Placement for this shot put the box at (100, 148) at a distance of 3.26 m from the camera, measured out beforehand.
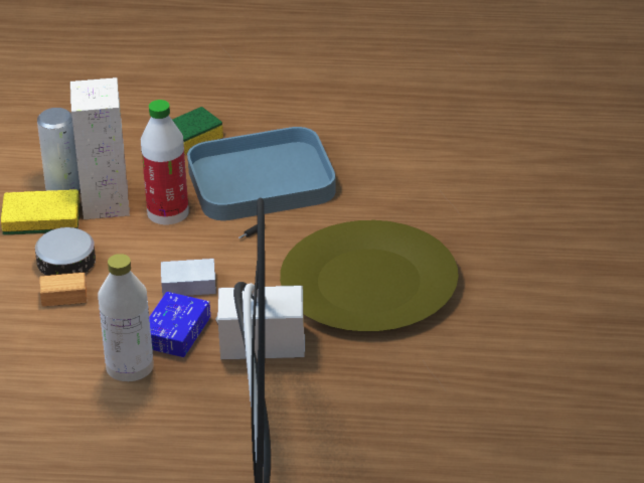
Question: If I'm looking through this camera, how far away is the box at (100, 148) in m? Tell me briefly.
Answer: Depth: 3.26 m.

